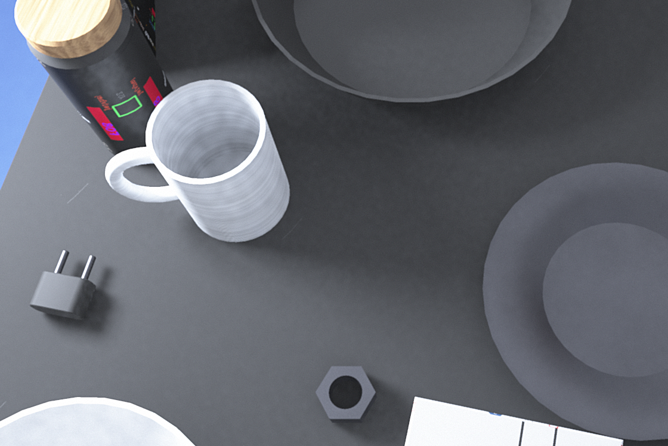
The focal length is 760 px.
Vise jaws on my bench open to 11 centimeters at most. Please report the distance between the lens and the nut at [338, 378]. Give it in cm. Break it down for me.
Real size ≈ 3.1 cm
Edges: (323, 406), (369, 382)
Size in pixels = √((369 − 323)² + (406 − 382)²) = 52 px
Depth = focal length × real size ÷ size in pixels = 760 × 3.1 ÷ 52 = 45.3 cm
